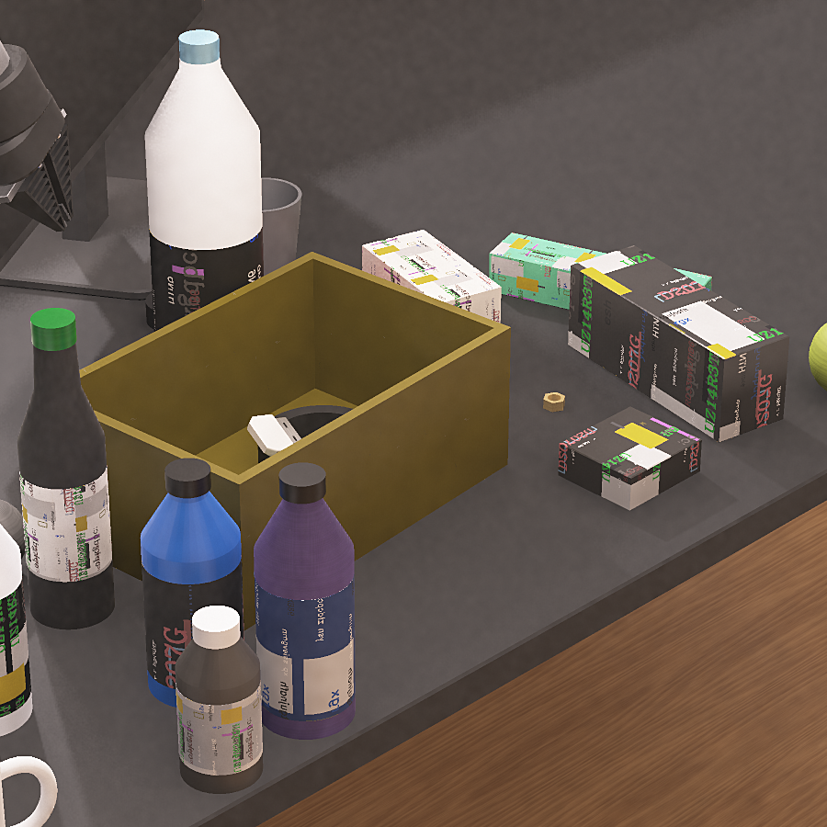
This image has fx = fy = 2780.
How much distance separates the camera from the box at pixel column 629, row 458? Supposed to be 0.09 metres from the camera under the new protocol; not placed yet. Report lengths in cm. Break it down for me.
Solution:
Physical span ≈ 8.6 cm
Endpoints: (577, 433), (680, 481)
Span in pixels = sqrt((680 - 577)^2 + (481 - 433)^2) = 114 px
Depth = focal length * physical span / span in pixels = 2780 * 8.6 / 114 = 209.7 cm
